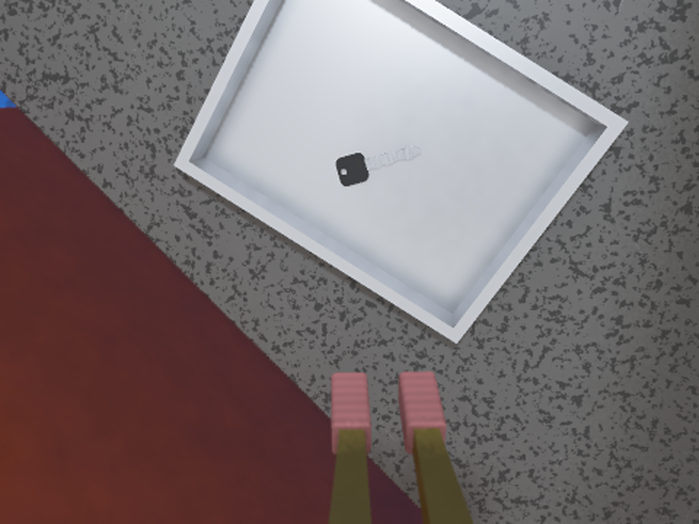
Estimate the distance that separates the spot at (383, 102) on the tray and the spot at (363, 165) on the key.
0.039 metres
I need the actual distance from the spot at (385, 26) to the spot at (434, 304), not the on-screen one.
0.171 metres
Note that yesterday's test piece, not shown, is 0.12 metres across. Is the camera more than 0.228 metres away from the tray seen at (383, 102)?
yes
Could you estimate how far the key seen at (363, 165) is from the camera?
0.365 metres
